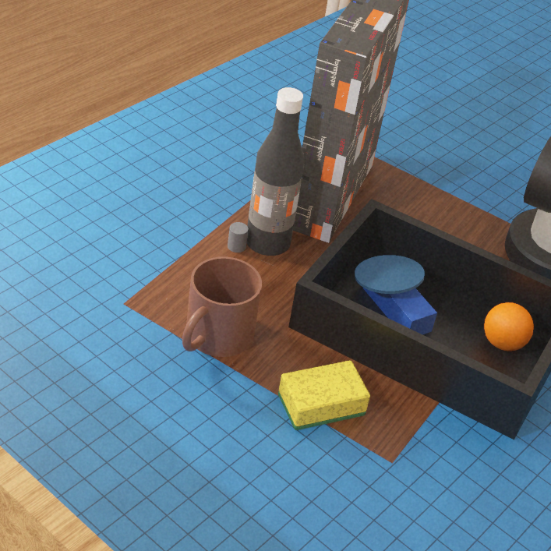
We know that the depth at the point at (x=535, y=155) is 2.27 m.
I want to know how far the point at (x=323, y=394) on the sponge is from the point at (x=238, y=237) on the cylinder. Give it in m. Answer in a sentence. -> The direct distance between the point at (x=323, y=394) on the sponge and the point at (x=238, y=237) on the cylinder works out to 0.38 m.
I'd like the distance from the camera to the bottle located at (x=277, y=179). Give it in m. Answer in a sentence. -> Along the camera's viewing axis, the bottle located at (x=277, y=179) is 1.83 m out.
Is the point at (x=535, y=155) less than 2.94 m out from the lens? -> yes
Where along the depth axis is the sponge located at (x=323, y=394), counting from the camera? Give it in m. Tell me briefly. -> The sponge located at (x=323, y=394) sits 1.66 m from the camera.
